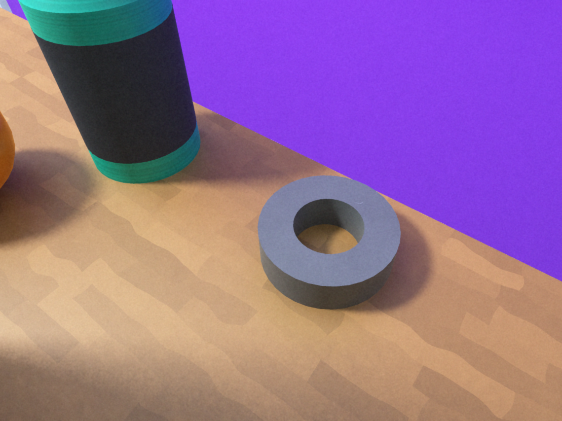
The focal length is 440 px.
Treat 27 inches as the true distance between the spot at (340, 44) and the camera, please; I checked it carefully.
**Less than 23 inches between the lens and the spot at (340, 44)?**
no

